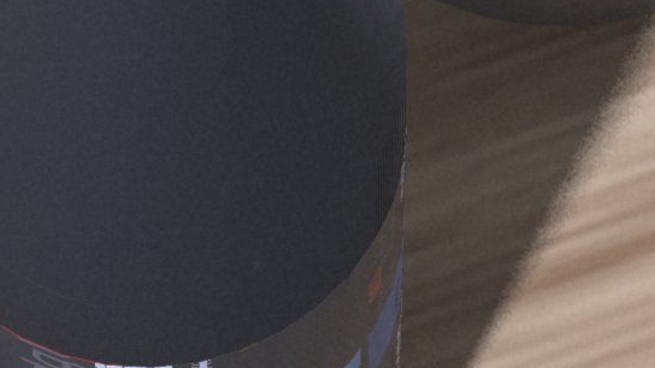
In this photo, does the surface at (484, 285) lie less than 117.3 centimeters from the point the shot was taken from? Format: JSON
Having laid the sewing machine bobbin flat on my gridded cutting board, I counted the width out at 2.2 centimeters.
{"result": true}
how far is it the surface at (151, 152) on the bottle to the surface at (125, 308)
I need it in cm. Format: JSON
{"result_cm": 2.8}
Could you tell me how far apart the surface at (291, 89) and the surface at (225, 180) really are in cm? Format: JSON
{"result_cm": 1.3}
